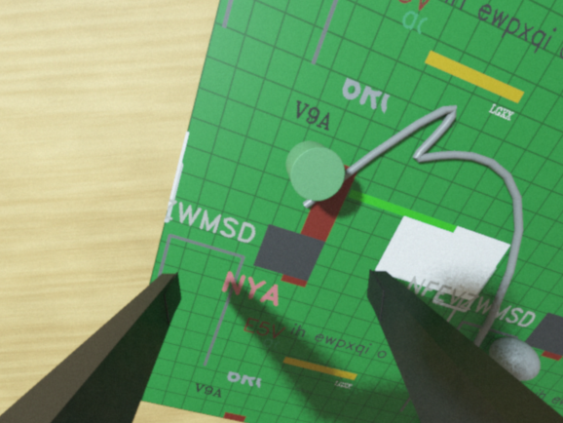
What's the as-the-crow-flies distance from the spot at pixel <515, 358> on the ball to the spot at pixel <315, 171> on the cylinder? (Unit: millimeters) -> 189
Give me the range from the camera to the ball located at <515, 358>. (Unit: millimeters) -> 194
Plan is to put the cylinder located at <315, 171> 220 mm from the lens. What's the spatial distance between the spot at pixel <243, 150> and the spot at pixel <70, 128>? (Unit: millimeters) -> 92
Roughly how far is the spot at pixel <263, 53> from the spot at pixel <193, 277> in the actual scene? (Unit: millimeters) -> 136
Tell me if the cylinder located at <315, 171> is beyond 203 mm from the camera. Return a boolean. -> False
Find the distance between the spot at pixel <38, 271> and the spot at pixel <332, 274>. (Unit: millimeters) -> 186
